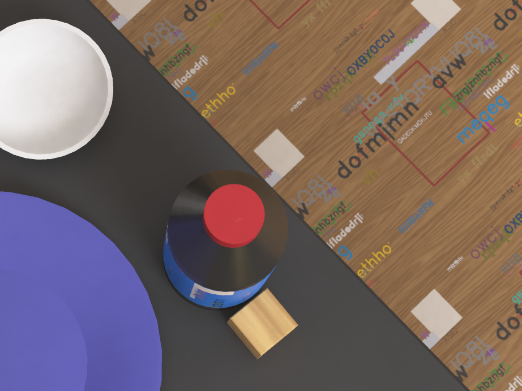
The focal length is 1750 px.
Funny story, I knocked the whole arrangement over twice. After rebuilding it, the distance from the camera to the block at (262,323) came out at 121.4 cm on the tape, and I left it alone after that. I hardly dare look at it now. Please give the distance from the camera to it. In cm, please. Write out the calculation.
Depth: about 121.4 cm, as given
Answer: 121.4 cm
